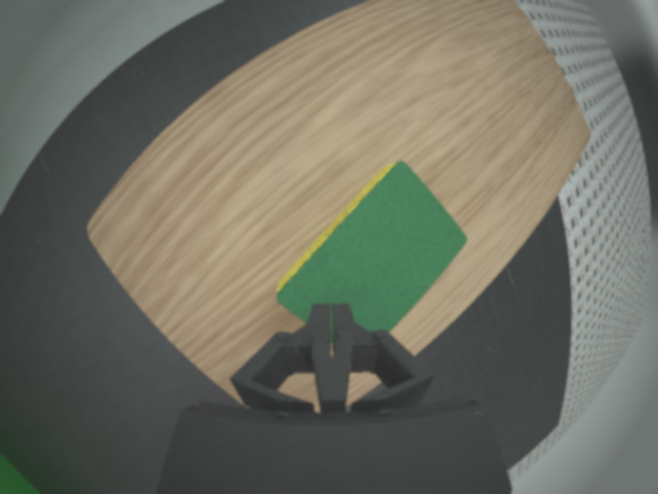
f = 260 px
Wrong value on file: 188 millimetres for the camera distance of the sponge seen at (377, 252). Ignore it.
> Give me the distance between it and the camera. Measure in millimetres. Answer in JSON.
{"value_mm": 148}
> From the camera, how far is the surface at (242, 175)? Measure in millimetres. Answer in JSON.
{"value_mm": 157}
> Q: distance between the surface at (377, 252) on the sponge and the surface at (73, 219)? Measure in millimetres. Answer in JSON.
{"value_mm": 237}
